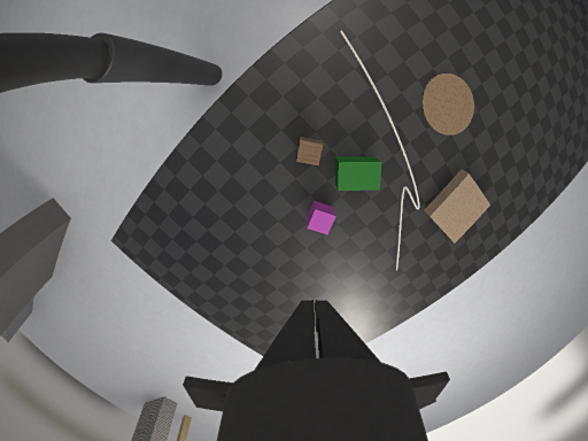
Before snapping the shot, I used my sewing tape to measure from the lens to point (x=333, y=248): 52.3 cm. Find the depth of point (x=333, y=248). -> 52.3 cm
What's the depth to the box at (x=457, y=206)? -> 44.4 cm
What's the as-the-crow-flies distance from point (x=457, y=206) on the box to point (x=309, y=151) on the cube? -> 31 cm
